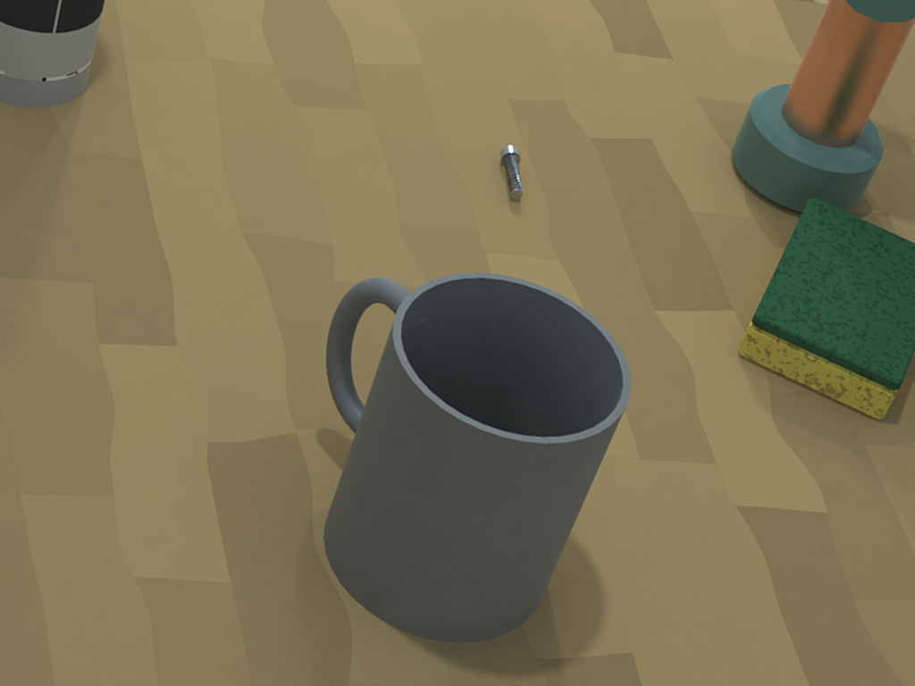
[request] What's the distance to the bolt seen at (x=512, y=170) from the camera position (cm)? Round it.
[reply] Approx. 108 centimeters
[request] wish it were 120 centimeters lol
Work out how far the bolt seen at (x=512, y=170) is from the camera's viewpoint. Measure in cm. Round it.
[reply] Approx. 108 centimeters
